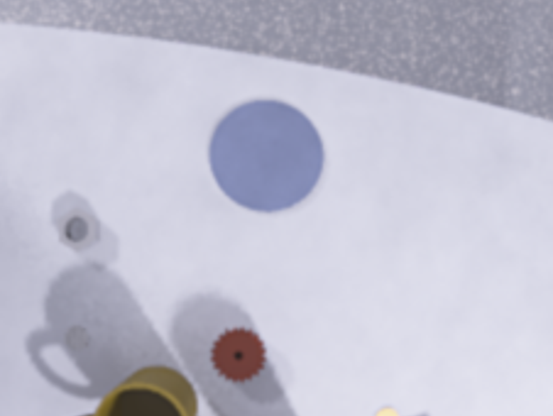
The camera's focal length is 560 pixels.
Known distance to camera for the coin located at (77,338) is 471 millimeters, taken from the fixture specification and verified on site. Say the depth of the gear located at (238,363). 459 millimeters.
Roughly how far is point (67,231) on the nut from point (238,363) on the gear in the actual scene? 193 millimeters.
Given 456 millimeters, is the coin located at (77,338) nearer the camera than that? No.
